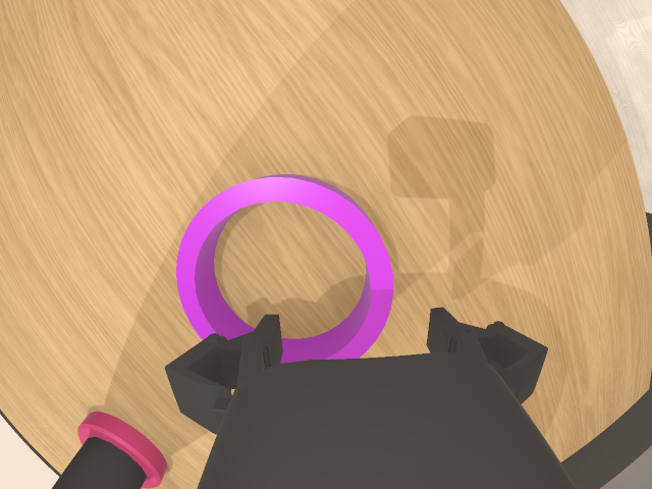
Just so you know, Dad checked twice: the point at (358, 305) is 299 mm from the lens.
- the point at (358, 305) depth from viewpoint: 299 mm
